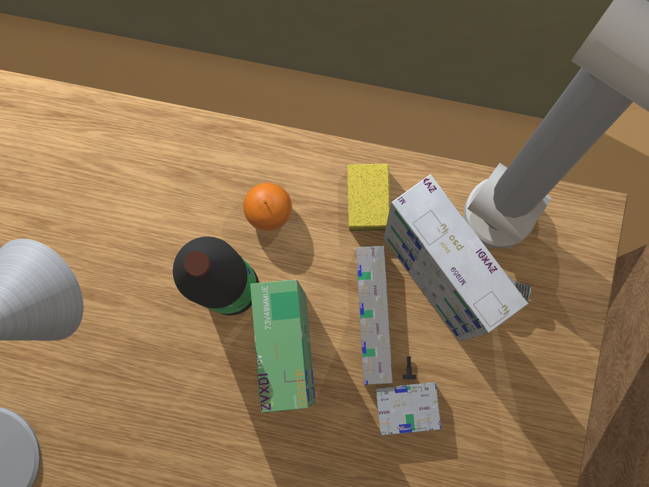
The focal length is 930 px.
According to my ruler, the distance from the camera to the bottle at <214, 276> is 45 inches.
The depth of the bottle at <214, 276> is 45 inches.
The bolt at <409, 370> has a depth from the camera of 54.3 inches.
